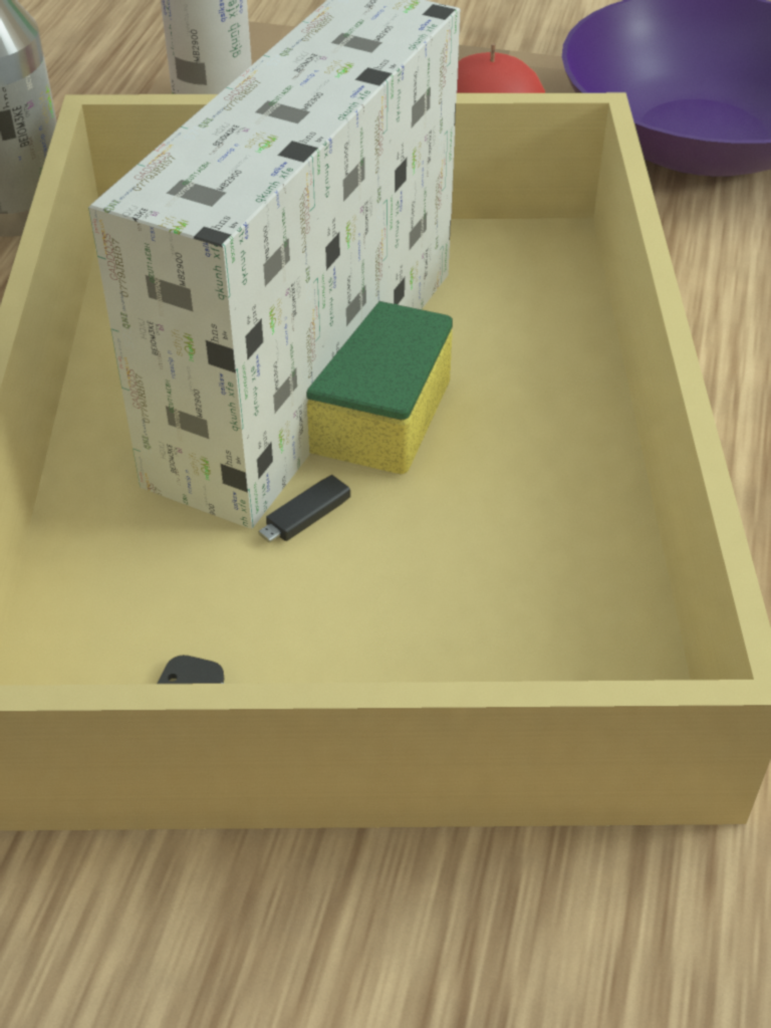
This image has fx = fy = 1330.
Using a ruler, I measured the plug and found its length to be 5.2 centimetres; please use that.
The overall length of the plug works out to 5.2 centimetres.
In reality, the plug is 1.7 centimetres wide.
